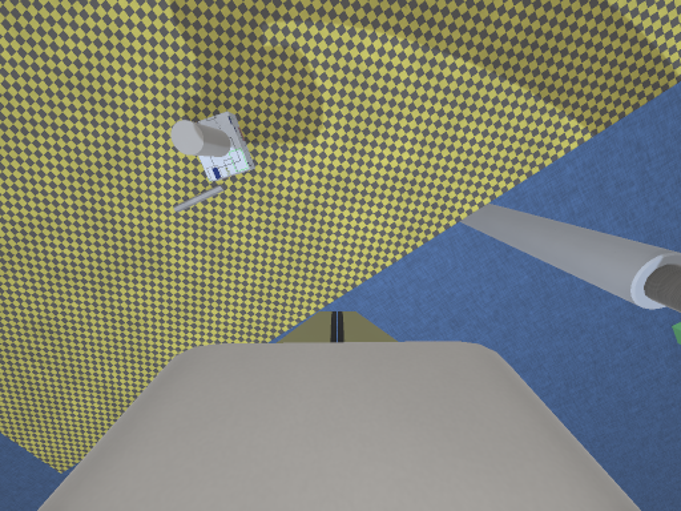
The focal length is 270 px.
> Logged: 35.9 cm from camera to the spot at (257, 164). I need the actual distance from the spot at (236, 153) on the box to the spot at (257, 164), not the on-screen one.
3.4 cm
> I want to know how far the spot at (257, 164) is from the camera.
35.9 cm
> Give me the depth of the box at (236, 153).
33 cm
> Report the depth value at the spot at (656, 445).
153.3 cm
